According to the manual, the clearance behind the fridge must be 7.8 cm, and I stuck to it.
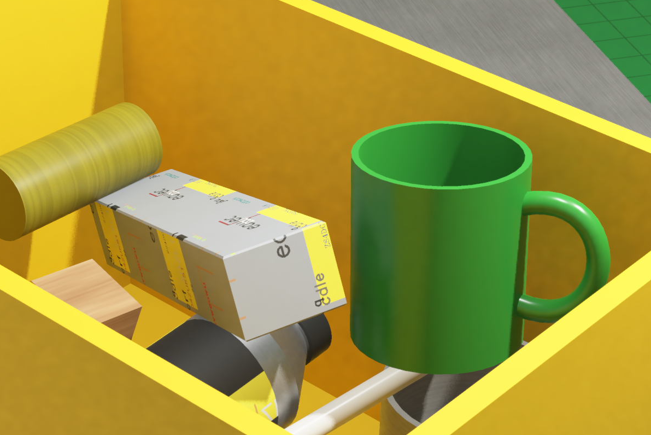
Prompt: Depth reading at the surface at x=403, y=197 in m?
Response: 0.74 m

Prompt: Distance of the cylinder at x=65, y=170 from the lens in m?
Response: 0.865 m

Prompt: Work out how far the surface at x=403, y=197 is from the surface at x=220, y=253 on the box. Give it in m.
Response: 0.076 m

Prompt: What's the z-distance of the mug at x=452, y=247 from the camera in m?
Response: 0.744 m

